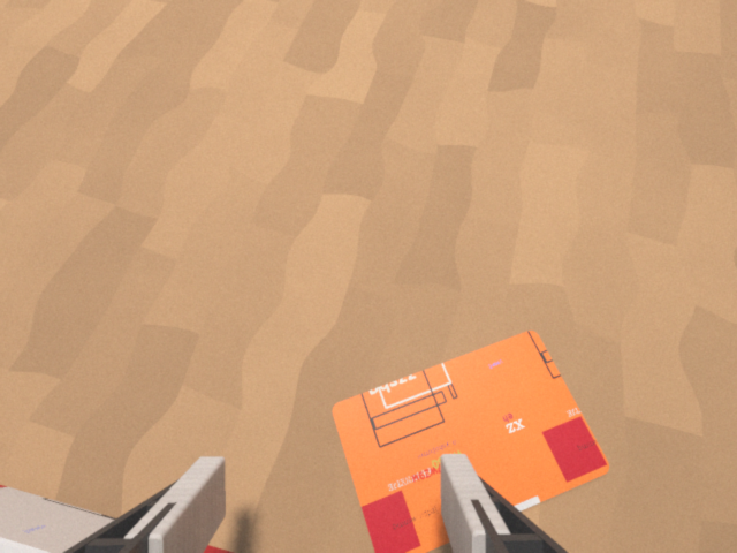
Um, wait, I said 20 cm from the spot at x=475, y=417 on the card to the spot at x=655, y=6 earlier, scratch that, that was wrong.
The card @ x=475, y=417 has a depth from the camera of 14 cm.
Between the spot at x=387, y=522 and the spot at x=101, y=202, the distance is 18.5 cm.
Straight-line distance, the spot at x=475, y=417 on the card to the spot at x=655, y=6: 26.7 cm.
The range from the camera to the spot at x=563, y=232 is 17 cm.
